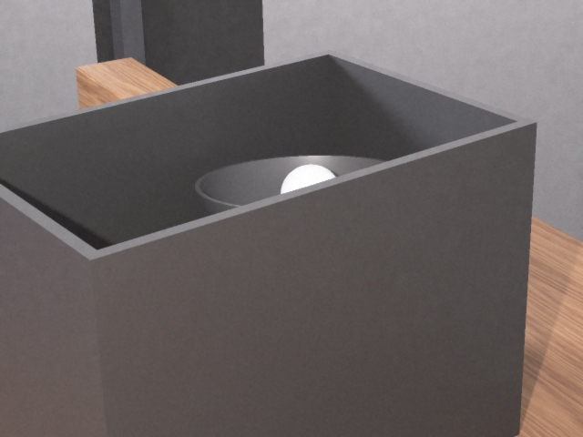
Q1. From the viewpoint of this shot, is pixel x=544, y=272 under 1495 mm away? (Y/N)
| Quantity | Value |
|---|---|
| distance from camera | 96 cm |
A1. Y.

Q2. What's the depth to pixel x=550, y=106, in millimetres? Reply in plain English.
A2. Depth: 2993 mm.

